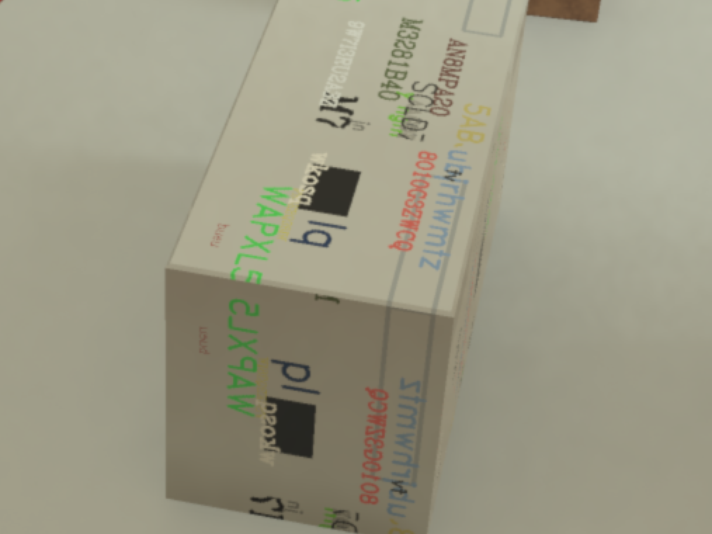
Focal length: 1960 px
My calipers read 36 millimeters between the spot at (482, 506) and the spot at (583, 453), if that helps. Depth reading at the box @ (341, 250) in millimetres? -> It's 469 millimeters away.
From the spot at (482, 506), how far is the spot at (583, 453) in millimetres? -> It comes to 36 millimeters.
